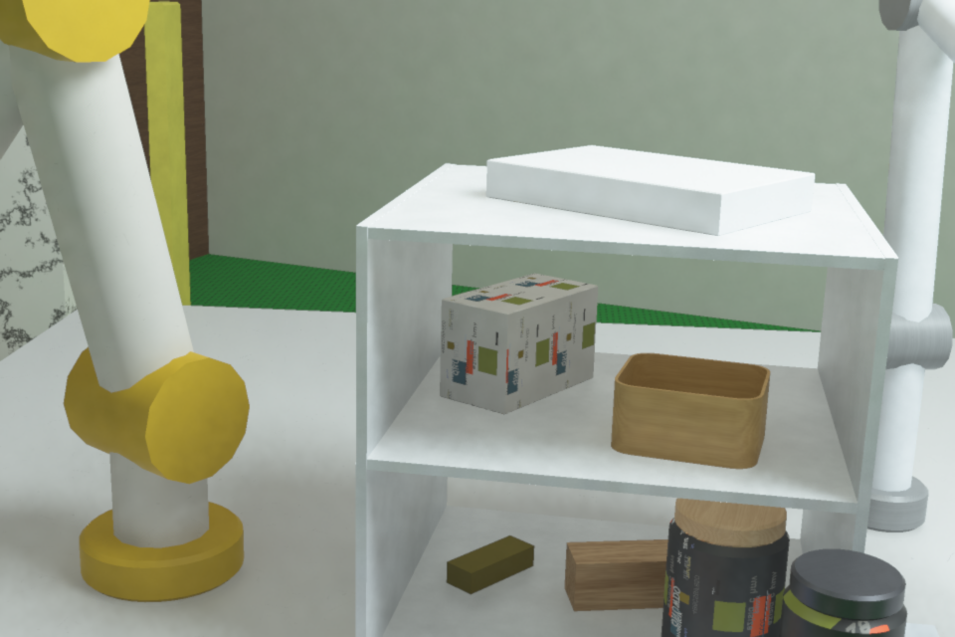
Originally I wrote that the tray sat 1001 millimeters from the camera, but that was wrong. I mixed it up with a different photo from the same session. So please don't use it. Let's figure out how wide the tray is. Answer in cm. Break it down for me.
Depth ≈ 84.0 cm
Endpoints: (614, 402), (765, 418)
Size in pixels = √((765 − 614)² + (418 − 402)²) = 152 px
Focal length ≈ 1260 px
Actual size = depth × size in pixels / focal length = 84.0 × 152 / 1260 = 10.1 cm
